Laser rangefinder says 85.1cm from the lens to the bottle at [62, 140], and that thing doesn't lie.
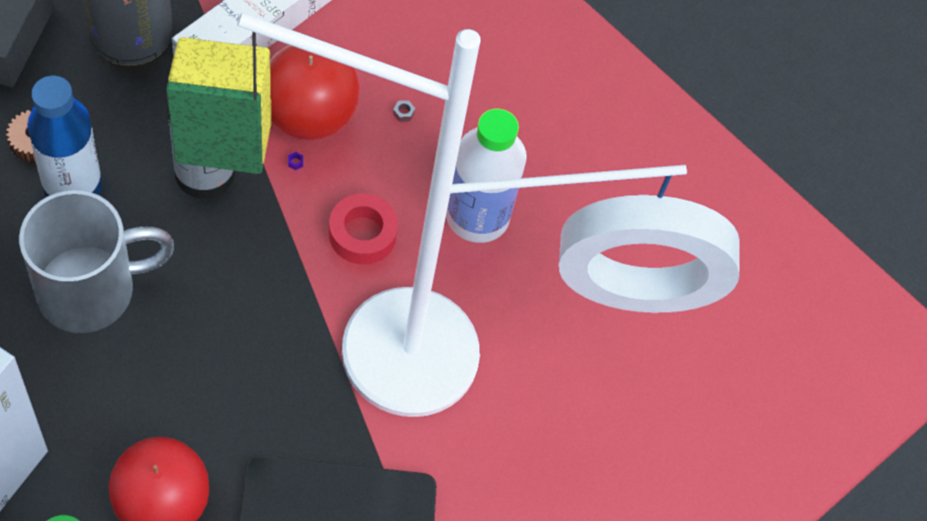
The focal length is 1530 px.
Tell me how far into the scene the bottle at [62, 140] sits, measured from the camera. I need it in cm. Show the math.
Distance = 85.1 cm (as stated)
Answer: 85.1 cm
